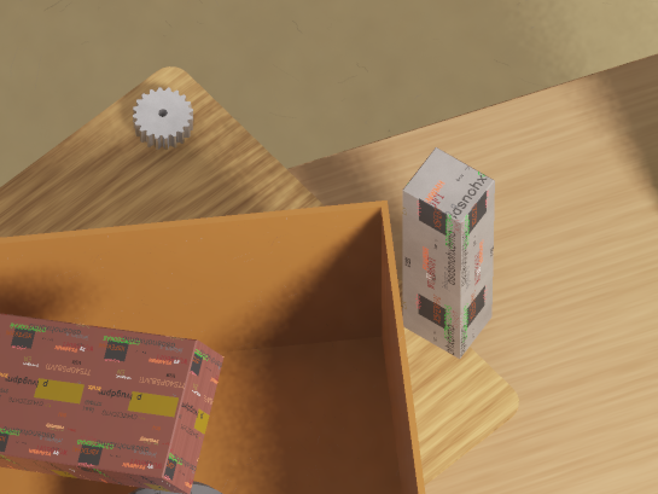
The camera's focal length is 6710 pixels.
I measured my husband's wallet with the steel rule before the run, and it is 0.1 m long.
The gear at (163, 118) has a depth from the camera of 4.53 m.
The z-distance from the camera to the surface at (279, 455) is 4.41 m.
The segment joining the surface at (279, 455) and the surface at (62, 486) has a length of 0.14 m.
